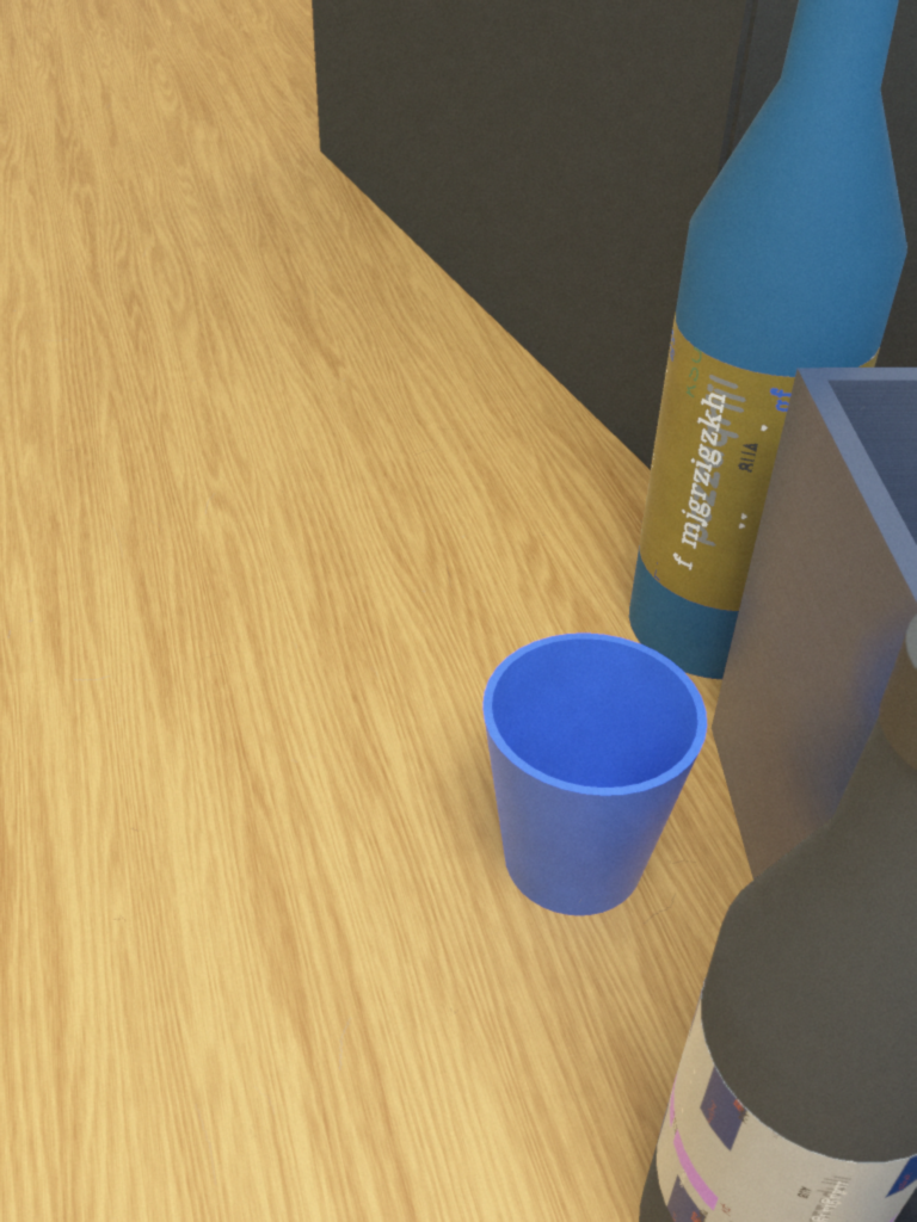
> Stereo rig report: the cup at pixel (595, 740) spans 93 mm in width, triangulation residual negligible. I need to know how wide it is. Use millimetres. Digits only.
93
